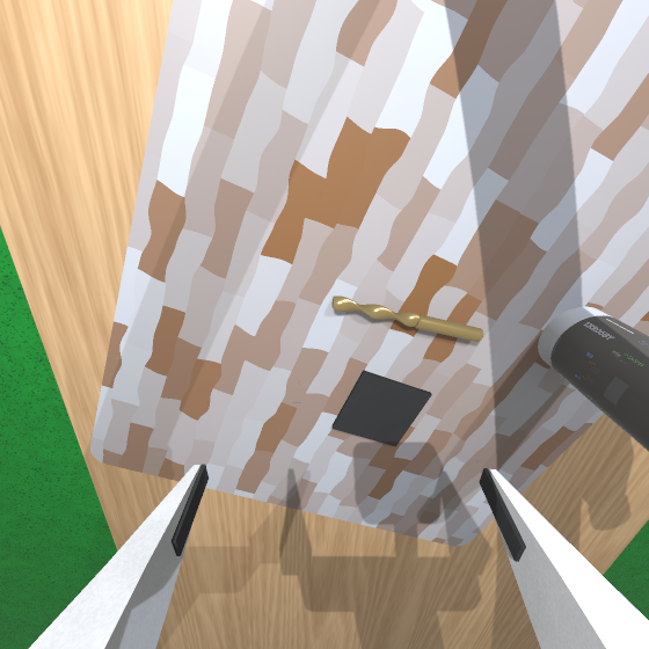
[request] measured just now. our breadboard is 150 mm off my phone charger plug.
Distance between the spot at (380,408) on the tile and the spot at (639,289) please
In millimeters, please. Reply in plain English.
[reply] Looks like 201 mm.
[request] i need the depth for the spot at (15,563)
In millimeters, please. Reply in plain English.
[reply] It's roughly 1617 mm from the lens.
